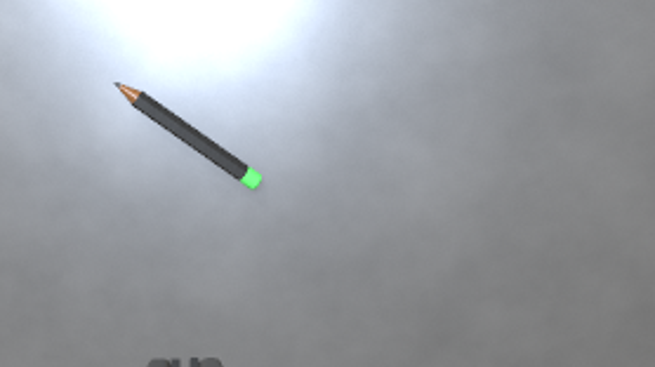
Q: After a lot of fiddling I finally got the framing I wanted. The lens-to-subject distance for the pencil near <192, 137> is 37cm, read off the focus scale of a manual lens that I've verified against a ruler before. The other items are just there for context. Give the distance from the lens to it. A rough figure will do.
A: 37cm
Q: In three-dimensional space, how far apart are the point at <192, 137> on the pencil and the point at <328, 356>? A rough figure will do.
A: 15cm
